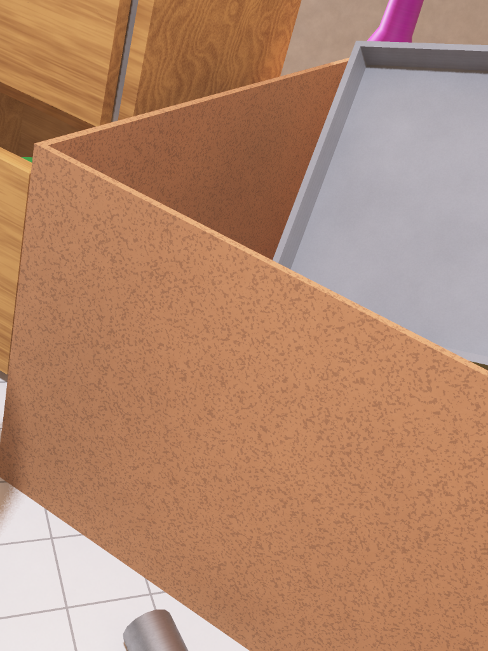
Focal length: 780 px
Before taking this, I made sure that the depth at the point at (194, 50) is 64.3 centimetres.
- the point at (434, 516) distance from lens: 40.3 centimetres
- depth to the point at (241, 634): 51.4 centimetres
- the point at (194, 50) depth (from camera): 64.3 centimetres
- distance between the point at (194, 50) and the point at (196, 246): 29.5 centimetres
